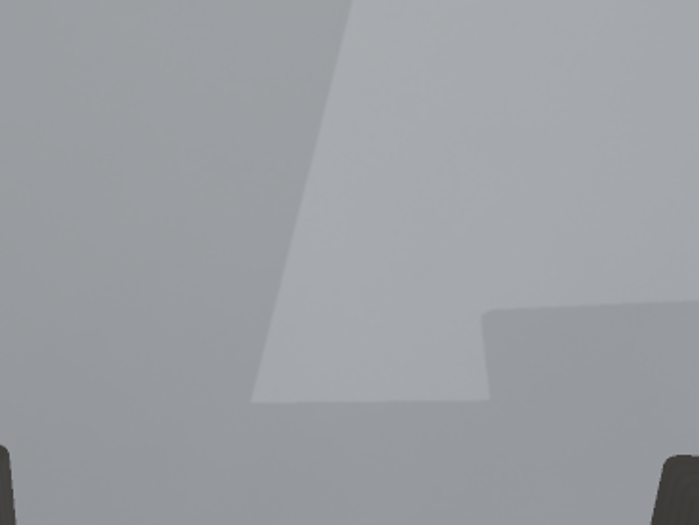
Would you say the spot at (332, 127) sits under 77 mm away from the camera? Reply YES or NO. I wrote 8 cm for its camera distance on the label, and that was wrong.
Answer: NO
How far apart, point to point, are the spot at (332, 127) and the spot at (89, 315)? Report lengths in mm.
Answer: 41 mm
